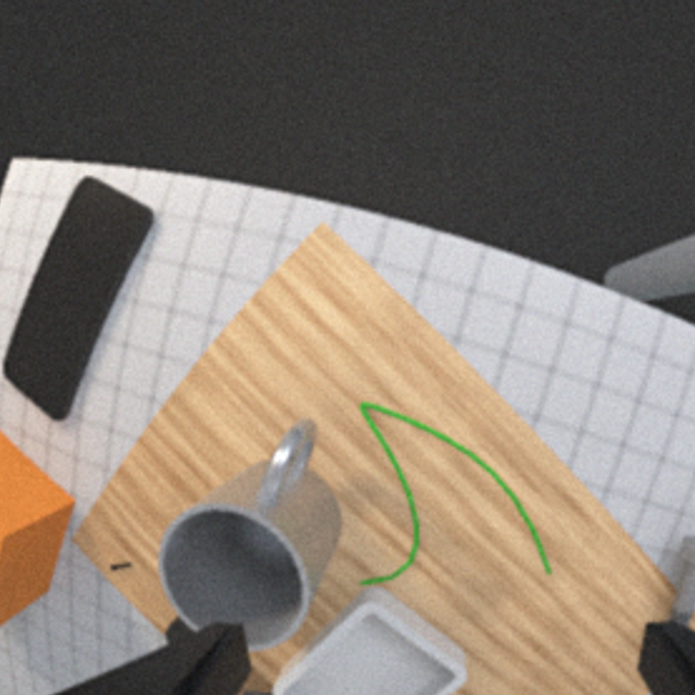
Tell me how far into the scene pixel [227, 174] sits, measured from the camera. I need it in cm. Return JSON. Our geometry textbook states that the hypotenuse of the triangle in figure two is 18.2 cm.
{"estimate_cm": 115}
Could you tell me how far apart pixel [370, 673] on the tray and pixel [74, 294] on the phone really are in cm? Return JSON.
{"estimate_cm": 31.2}
